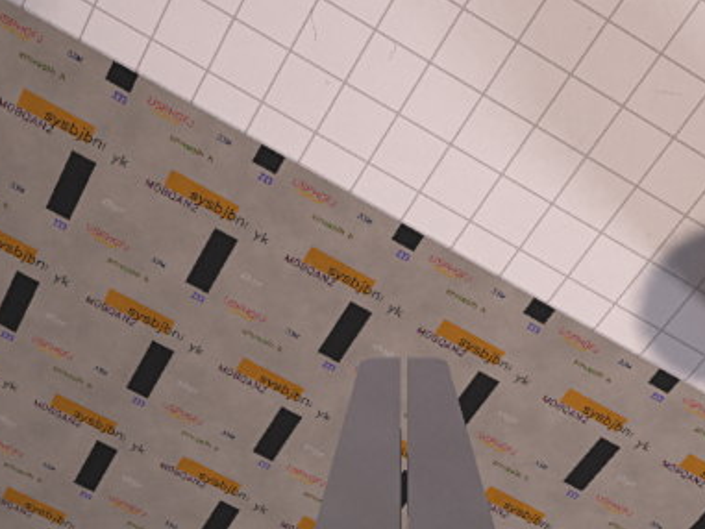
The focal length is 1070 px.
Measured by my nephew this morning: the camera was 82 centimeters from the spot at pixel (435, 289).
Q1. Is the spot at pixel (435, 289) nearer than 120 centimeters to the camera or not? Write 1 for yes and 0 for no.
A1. 1

